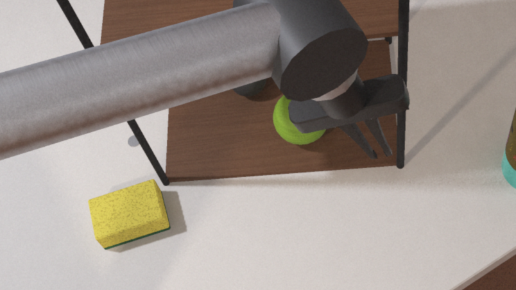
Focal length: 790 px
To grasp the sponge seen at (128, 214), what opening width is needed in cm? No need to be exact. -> ~7 cm
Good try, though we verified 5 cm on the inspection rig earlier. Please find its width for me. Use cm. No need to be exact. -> 5 cm
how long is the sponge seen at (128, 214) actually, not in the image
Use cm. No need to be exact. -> ~7 cm
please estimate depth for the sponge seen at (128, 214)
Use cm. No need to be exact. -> ~74 cm
